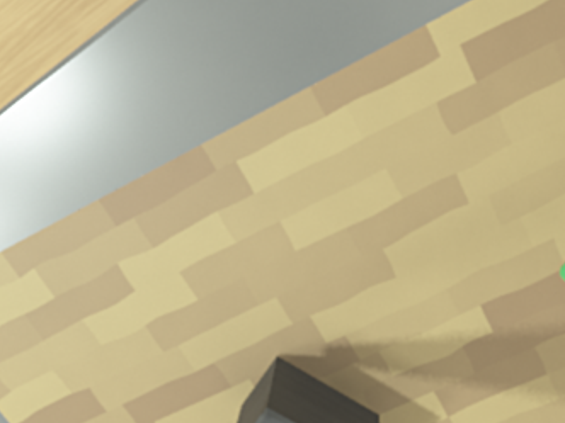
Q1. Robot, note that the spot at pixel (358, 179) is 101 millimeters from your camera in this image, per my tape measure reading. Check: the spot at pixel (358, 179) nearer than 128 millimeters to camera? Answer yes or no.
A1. yes

